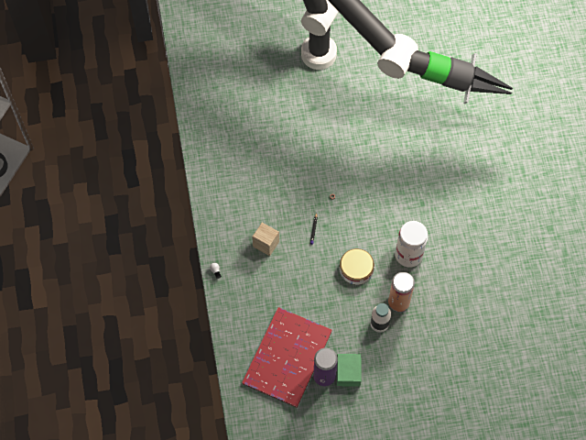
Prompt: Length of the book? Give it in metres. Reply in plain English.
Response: close to 0.21 m

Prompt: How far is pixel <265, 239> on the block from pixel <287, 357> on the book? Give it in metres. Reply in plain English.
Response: Straight line: 0.29 m.

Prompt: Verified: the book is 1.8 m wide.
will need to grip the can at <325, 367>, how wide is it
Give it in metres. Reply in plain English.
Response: 0.05 m

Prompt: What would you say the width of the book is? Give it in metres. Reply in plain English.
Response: Roughly 0.14 m. The 1.8 m figure must have the wrong number or unit.

